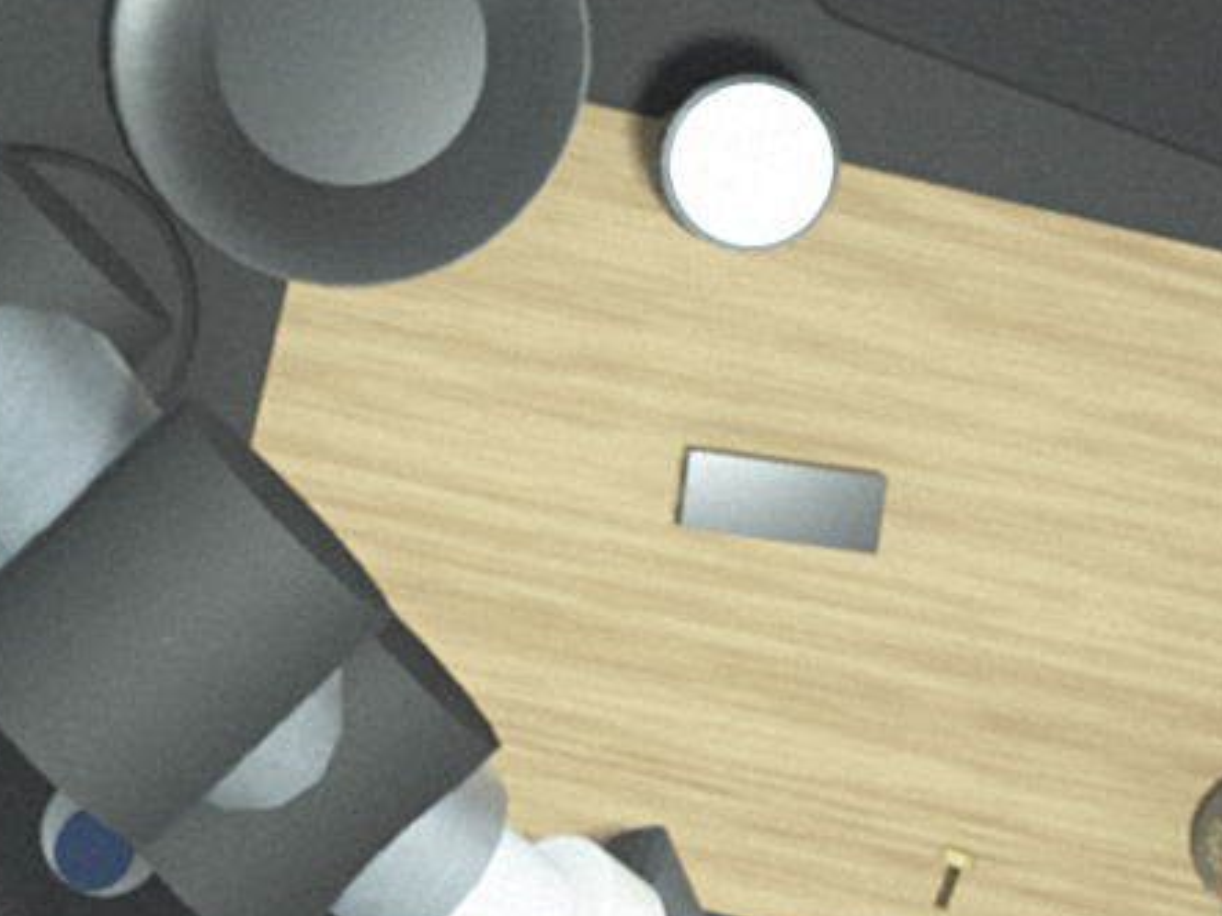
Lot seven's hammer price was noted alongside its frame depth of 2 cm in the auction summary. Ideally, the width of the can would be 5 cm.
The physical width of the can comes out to 7 cm.
